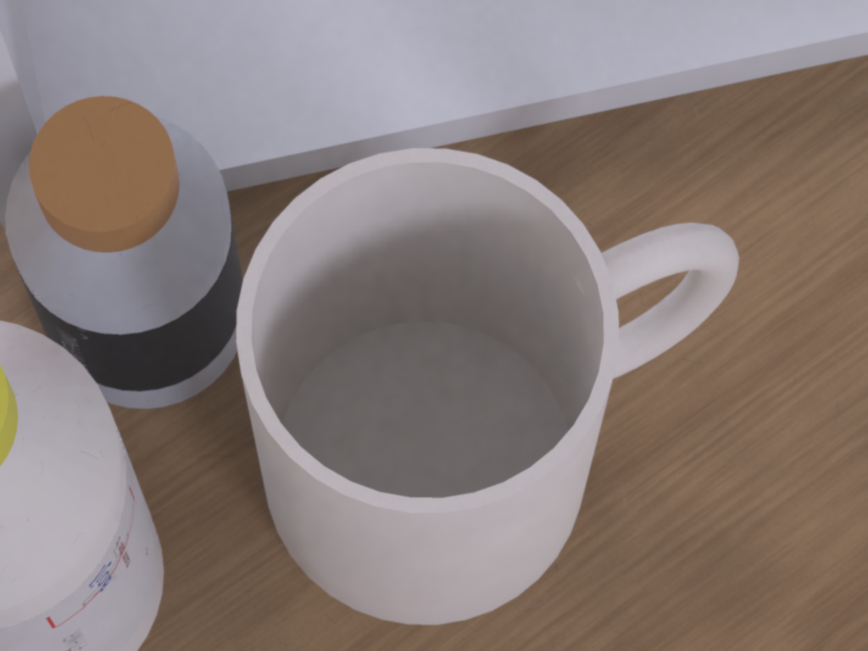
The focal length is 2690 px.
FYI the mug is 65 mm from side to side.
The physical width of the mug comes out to 65 mm.
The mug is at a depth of 501 mm.
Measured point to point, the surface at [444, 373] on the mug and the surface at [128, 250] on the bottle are 83 mm apart.
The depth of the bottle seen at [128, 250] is 440 mm.
